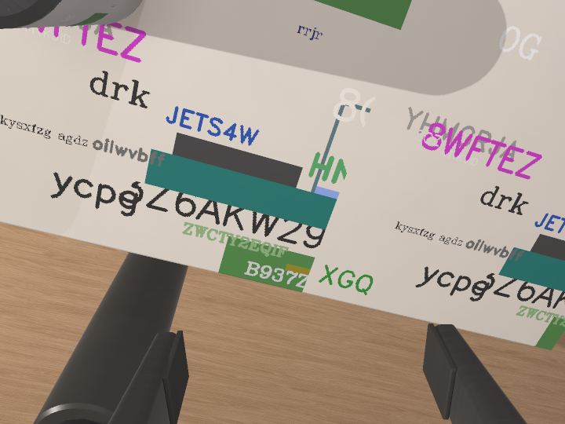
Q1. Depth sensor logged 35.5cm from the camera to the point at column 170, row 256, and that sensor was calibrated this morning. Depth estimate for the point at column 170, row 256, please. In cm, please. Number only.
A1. 35.5

